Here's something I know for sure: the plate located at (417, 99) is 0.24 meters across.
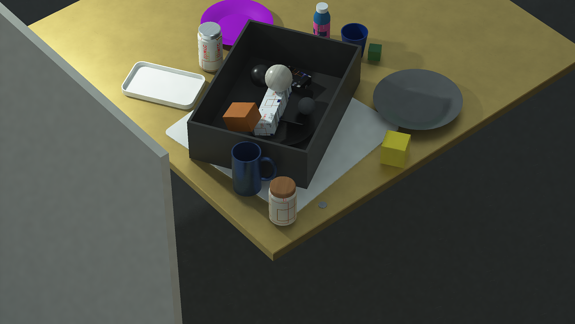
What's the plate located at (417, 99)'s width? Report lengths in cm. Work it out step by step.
Physical size ≈ 24.0 cm (your figure)
No estimate is needed, so the answer is 24.0 cm.
